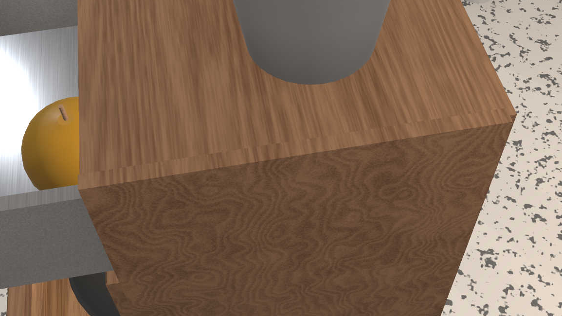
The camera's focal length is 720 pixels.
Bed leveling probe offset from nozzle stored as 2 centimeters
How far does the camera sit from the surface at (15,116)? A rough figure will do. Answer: Approximately 44 centimeters
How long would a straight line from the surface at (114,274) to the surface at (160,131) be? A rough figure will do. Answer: Approximately 11 centimeters
